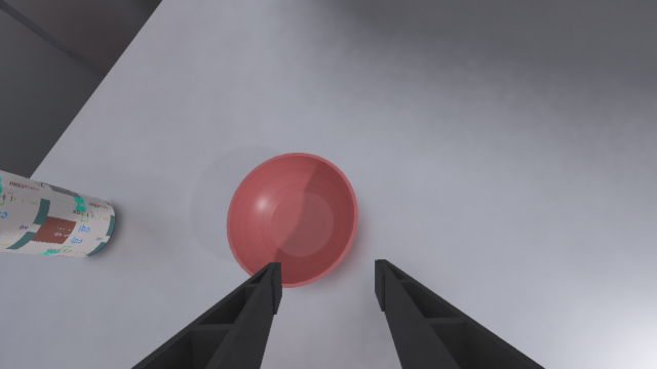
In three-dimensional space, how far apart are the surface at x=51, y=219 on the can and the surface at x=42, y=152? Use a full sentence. The straight-line distance between the surface at x=51, y=219 on the can and the surface at x=42, y=152 is 196.7 cm.
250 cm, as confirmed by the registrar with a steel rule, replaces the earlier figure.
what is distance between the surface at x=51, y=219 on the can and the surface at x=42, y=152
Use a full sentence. The segment joining the surface at x=51, y=219 on the can and the surface at x=42, y=152 has a length of 250 cm.
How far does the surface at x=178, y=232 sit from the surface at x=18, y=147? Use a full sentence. A string stretched from the surface at x=18, y=147 to the surface at x=178, y=232 would measure 277.3 cm.
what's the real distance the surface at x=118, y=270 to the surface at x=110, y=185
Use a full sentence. A string stretched from the surface at x=118, y=270 to the surface at x=110, y=185 would measure 13.3 cm.
